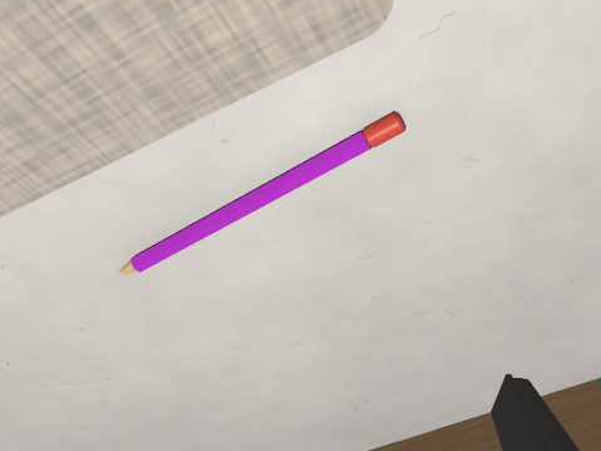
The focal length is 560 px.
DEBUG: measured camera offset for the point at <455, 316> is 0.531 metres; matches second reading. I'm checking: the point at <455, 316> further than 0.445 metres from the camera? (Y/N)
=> Y
